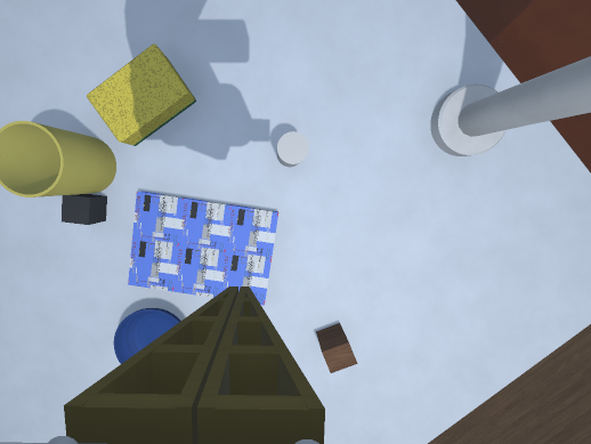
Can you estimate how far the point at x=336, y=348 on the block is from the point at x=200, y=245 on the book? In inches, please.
9 in.

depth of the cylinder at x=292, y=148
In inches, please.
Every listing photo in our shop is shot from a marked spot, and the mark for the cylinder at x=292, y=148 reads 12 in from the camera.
12 in.

